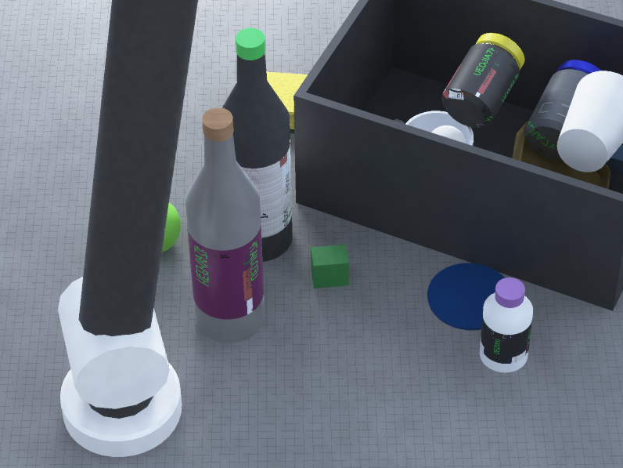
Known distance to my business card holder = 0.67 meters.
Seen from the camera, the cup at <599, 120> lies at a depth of 2.06 meters.
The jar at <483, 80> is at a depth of 2.13 meters.
